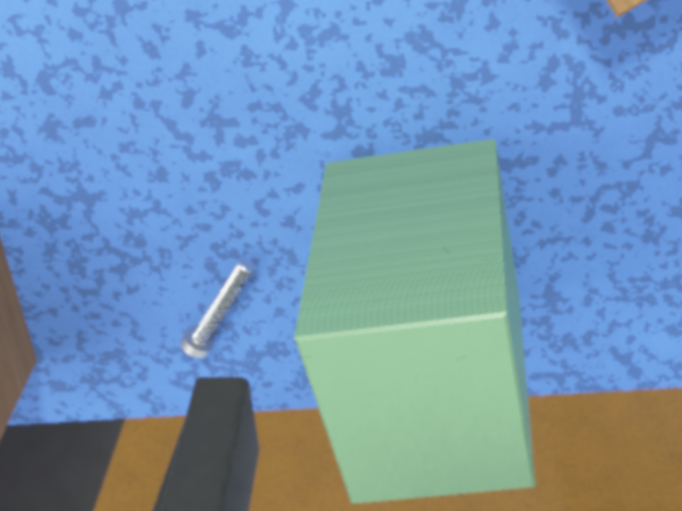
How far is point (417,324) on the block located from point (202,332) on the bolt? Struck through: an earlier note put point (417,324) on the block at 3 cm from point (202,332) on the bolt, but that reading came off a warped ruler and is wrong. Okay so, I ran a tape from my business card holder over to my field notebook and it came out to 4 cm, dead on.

10.6 cm

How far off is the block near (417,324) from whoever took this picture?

19.9 cm

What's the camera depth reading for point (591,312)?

28.1 cm

